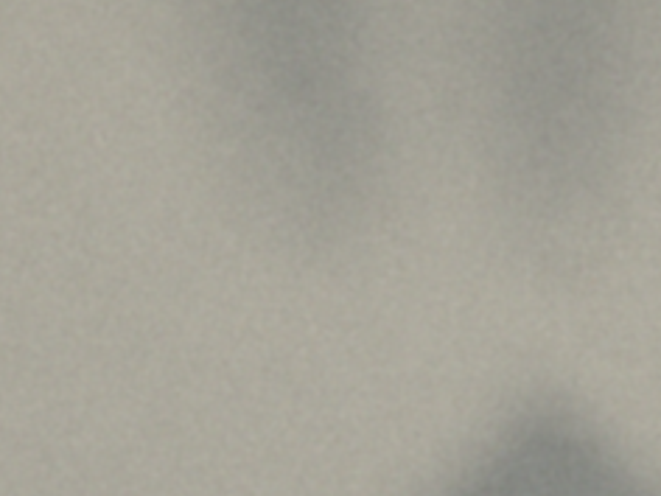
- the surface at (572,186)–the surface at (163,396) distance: 4.6 centimetres
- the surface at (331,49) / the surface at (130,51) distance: 1.9 centimetres
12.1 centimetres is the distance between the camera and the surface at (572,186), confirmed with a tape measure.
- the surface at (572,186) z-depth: 12.1 centimetres
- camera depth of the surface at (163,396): 12.8 centimetres
